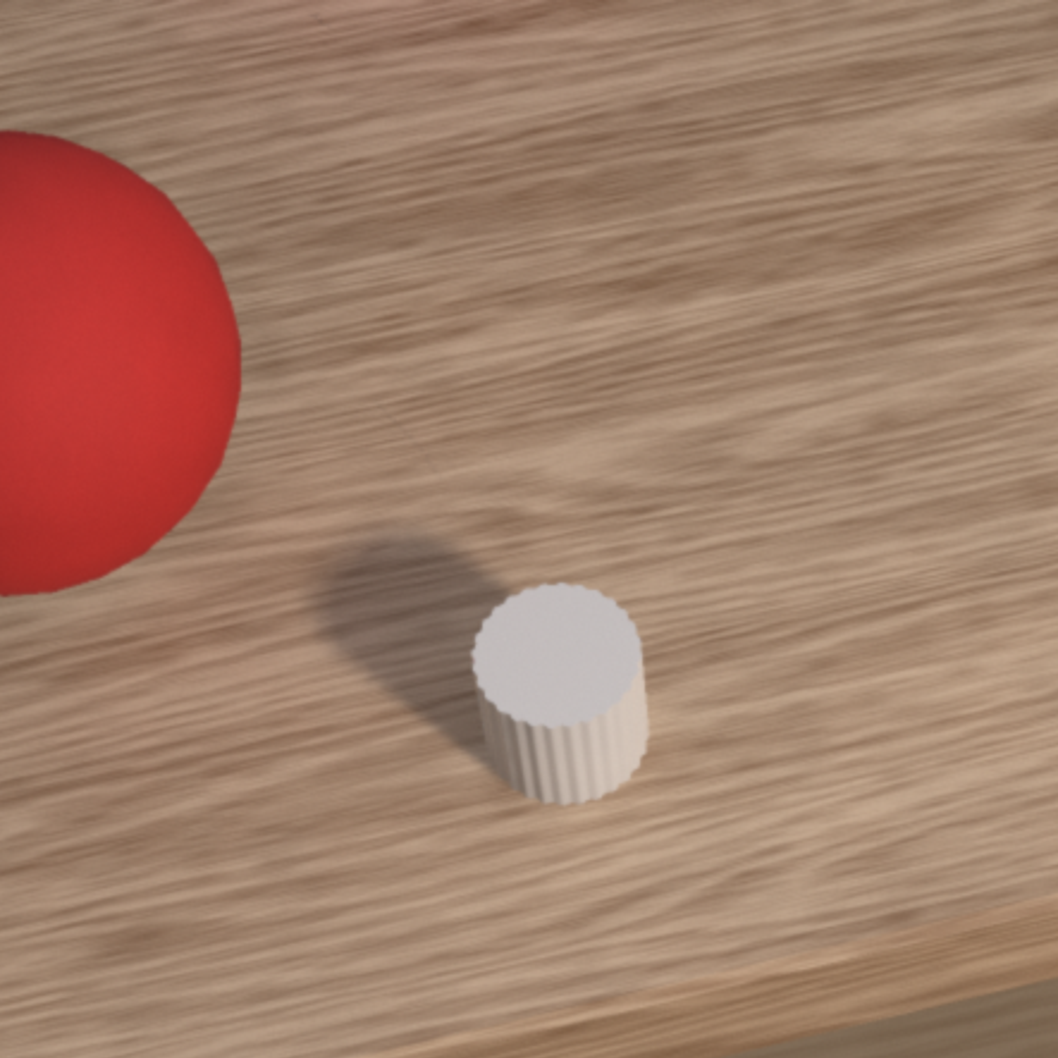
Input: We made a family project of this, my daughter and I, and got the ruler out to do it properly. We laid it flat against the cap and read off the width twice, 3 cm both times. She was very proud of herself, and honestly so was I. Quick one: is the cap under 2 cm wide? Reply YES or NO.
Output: NO.
